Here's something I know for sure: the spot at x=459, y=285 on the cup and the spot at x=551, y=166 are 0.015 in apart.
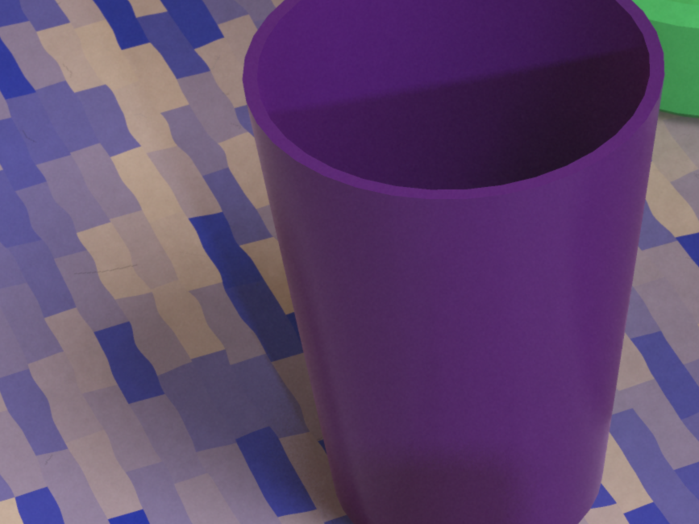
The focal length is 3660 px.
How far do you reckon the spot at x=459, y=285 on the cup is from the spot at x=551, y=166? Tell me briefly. About 3 in, going by the photo. Is 0.015 in a typo?
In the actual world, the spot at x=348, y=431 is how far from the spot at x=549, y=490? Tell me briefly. About 1.8 in apart.
